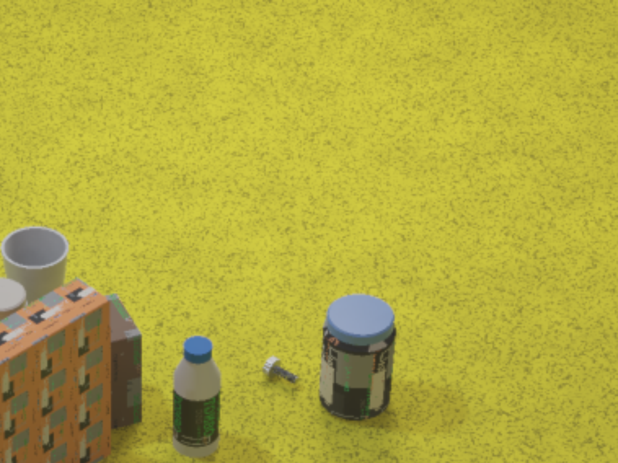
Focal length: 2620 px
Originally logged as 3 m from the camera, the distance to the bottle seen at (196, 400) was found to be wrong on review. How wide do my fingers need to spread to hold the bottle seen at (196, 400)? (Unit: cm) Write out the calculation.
Depth ≈ 274.5 cm
Edges: (173, 396), (219, 396)
Size in the image = 219 - 173 = 46 px
True size = depth · size in the image / focal length = 274.5 · 46 / 2620 = 4.8 cm
